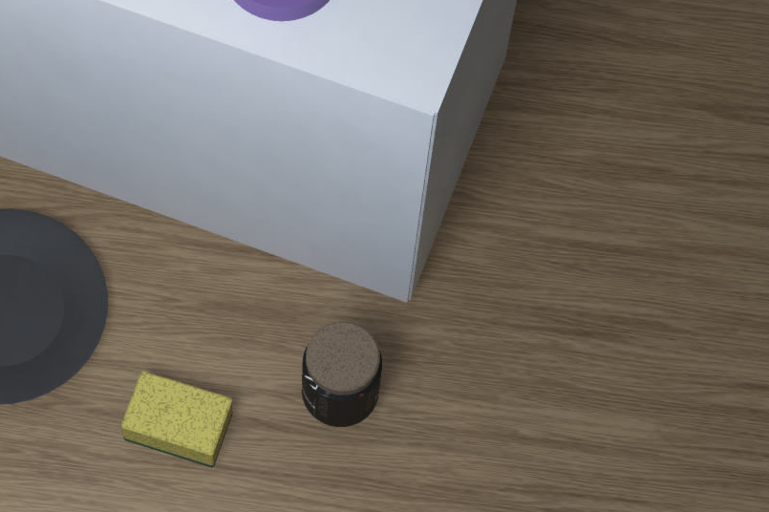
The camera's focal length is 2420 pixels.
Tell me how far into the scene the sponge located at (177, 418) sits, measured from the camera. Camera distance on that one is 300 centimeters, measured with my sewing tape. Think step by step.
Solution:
Depth = 300.0 cm (from the question)
Answer: 300.0 cm
